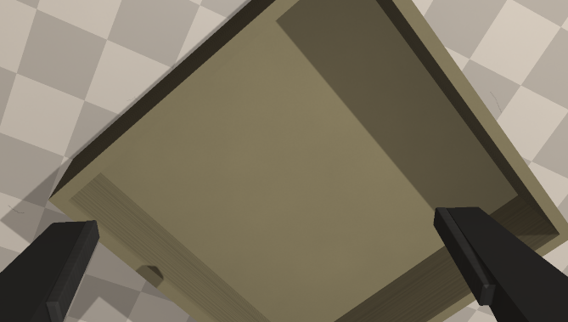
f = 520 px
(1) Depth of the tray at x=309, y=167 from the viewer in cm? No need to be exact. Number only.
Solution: 24
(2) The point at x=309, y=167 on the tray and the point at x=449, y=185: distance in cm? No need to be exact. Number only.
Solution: 7
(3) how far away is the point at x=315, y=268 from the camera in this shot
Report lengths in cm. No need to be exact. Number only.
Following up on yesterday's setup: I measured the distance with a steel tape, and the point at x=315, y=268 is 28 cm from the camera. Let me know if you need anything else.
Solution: 28
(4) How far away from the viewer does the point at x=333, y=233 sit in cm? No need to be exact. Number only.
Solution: 27
